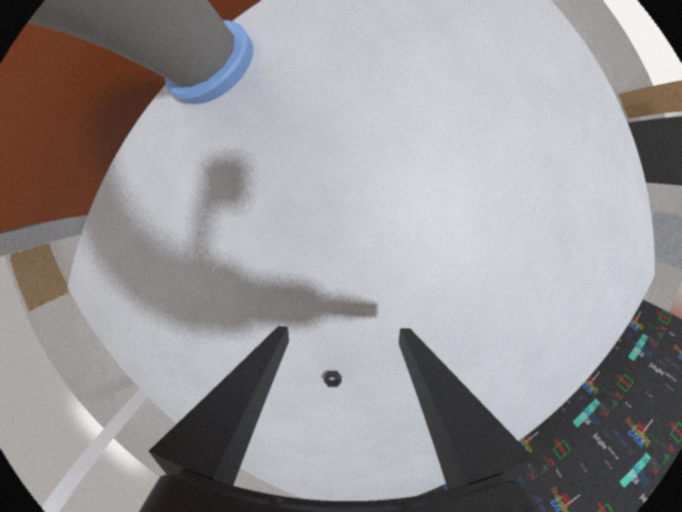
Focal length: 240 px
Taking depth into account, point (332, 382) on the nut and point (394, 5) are 38.7 centimetres apart.
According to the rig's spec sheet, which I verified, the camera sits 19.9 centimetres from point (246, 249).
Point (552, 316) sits 21.2 centimetres from the camera.
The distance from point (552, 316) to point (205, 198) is 40.2 centimetres.
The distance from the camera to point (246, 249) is 19.9 centimetres.
